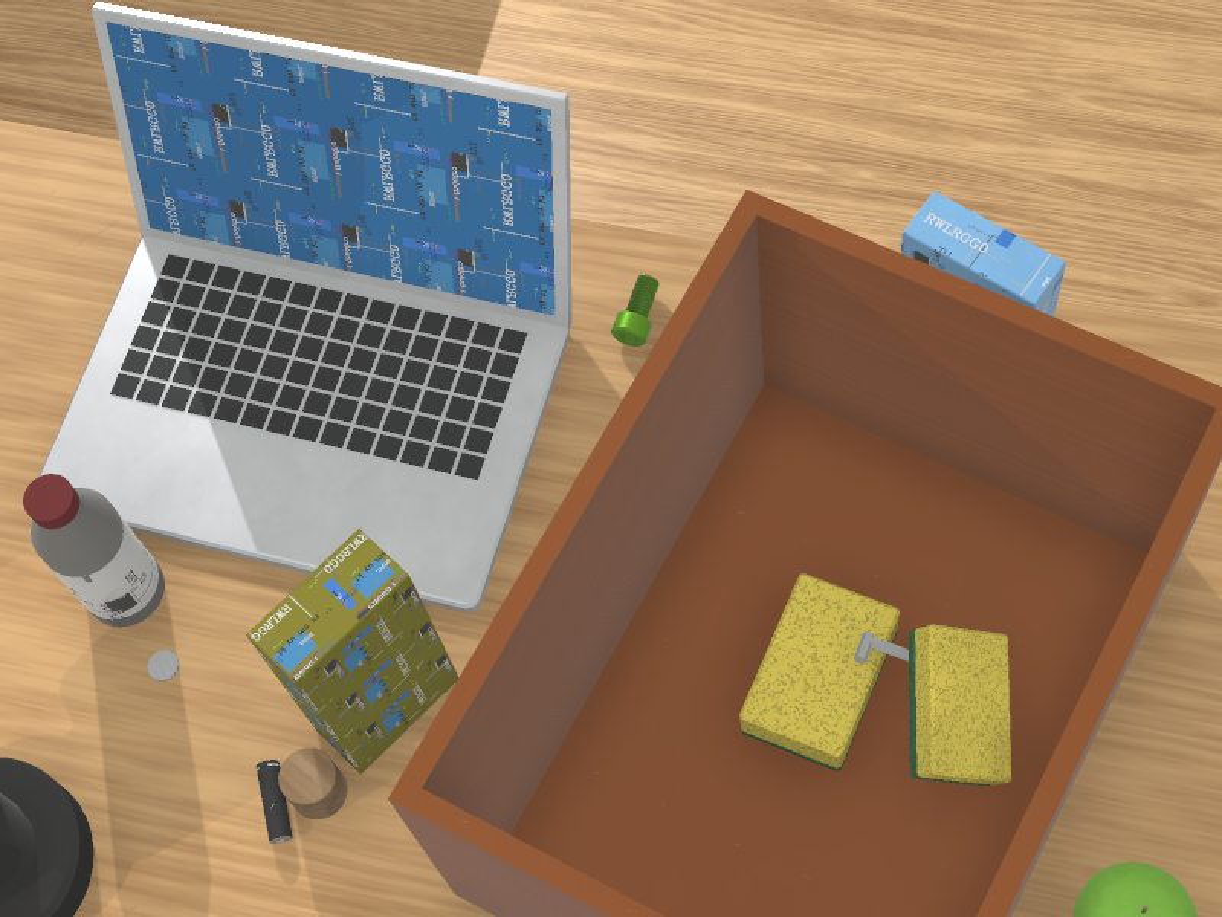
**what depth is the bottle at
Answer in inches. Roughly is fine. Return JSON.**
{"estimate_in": 49}

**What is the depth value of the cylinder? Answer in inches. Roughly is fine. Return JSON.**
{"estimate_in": 49}

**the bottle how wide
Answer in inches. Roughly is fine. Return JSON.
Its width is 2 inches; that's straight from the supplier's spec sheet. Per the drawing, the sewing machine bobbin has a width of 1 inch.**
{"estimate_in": 2}

